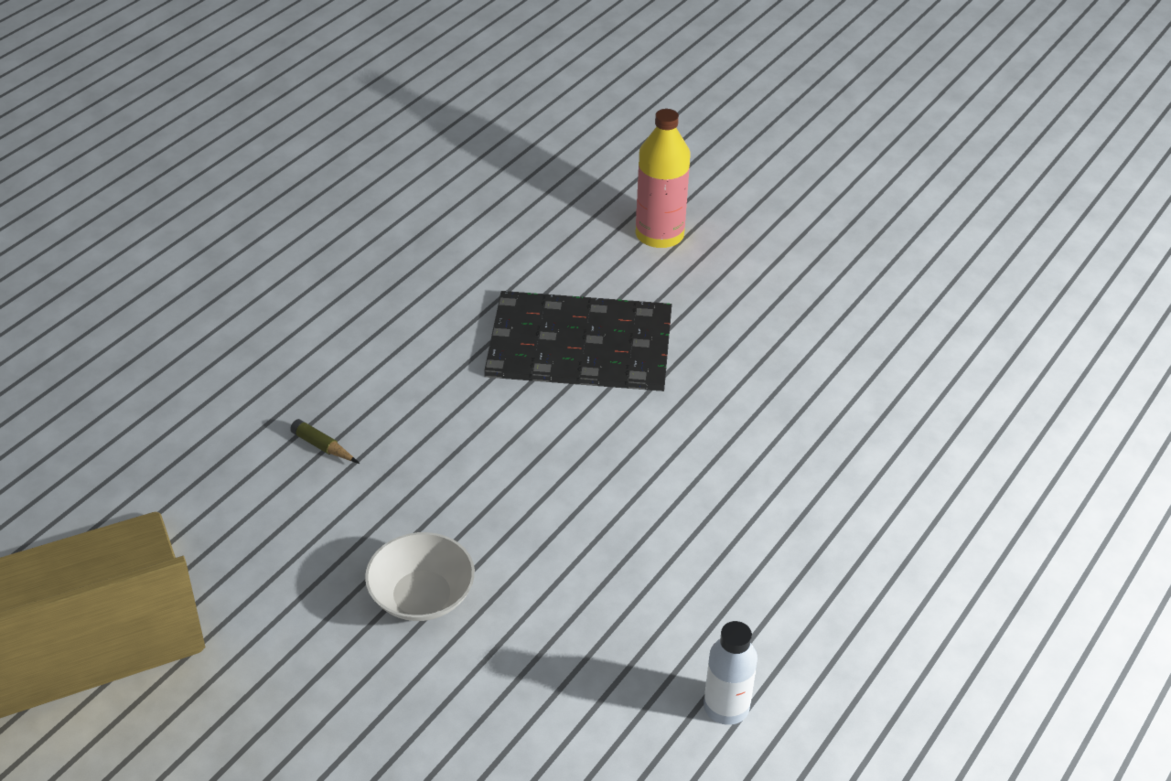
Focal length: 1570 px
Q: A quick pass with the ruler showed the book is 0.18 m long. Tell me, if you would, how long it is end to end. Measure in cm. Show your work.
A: Real span = 18.0 cm (from the question)
There's nothing to calculate: the length is 18.0 cm.
